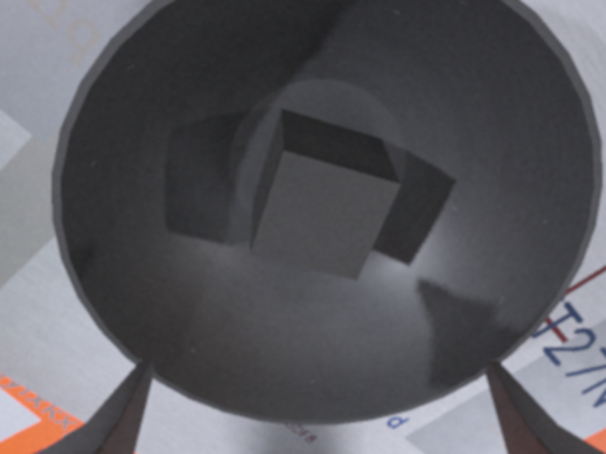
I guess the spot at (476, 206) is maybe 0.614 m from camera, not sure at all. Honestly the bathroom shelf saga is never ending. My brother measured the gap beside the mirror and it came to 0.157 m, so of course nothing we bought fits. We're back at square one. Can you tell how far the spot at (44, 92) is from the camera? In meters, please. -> 0.246 m
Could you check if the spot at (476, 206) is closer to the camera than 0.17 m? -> no
